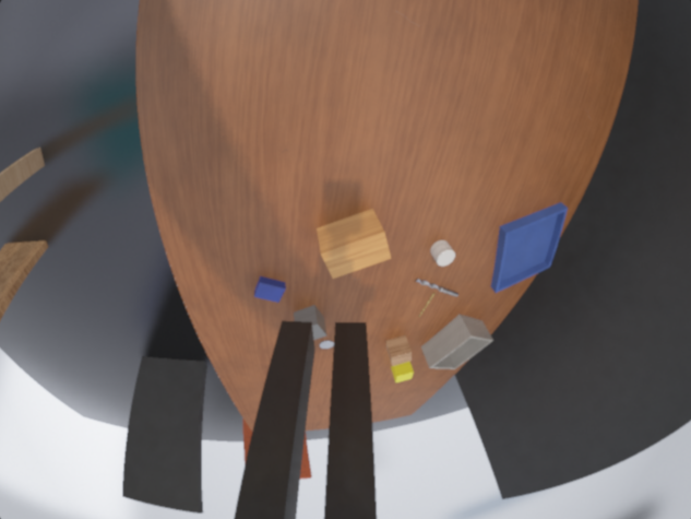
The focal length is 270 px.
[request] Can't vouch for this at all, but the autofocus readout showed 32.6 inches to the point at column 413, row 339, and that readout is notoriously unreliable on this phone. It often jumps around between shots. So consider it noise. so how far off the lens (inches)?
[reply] The camera sees the point at column 413, row 339 at a depth of 18.6 inches.
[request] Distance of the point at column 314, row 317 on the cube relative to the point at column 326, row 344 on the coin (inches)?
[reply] In the real scene, the point at column 326, row 344 on the coin and the point at column 314, row 317 on the cube are separated by 4.2 inches, point to point.
